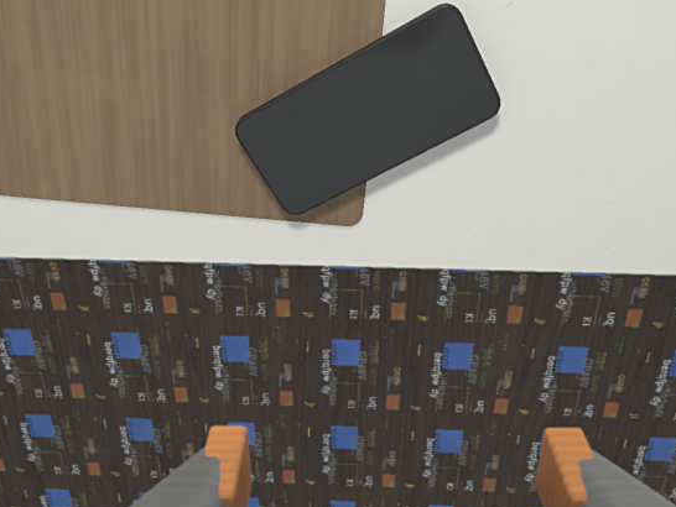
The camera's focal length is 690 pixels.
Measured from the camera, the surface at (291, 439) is 138.7cm away.
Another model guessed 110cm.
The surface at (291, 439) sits 138.7cm from the camera.
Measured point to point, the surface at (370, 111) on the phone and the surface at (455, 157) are 6.1cm apart.
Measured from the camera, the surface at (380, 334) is 126.1cm away.
